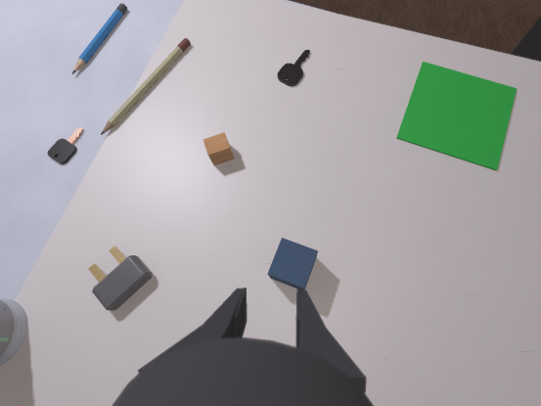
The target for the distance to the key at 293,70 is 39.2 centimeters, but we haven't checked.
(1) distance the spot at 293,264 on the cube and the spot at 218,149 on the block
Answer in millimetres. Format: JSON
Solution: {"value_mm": 126}
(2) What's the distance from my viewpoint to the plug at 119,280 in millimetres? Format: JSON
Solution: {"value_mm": 293}
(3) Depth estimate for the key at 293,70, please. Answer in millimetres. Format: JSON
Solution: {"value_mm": 362}
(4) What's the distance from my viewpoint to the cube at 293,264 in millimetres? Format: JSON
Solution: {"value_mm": 270}
